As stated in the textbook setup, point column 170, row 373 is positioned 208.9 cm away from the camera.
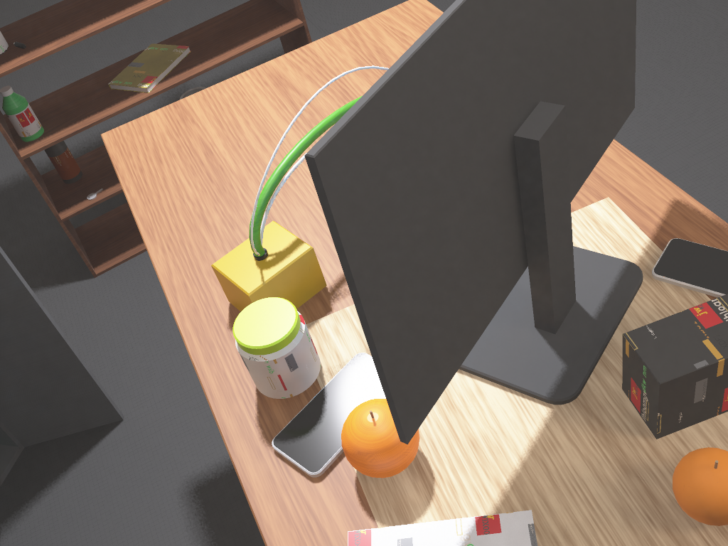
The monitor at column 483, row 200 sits 73.5 cm from the camera.
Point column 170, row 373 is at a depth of 208.9 cm.
